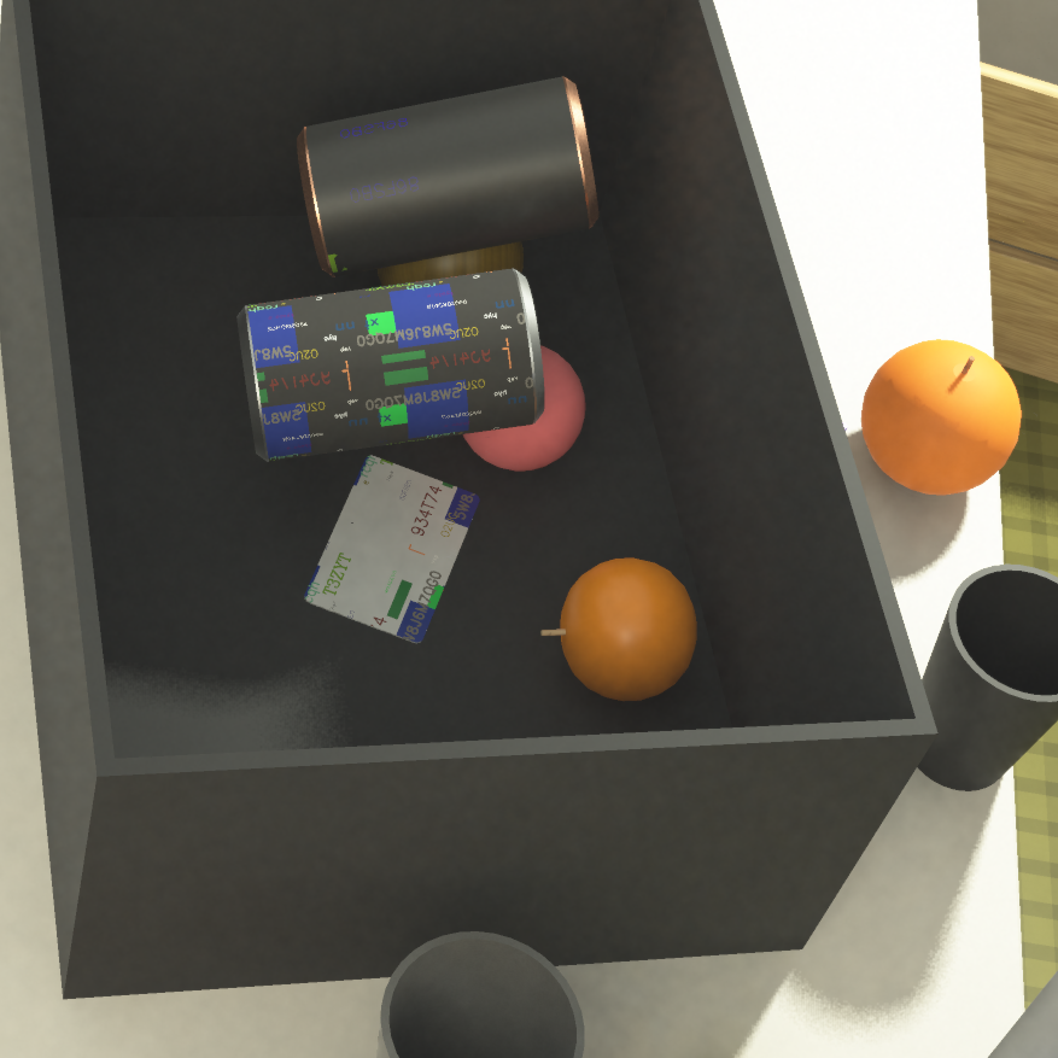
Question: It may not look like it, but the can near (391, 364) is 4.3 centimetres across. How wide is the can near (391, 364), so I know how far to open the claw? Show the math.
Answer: True size ≈ 4.3 cm (as stated)
Answer: 4.3 cm
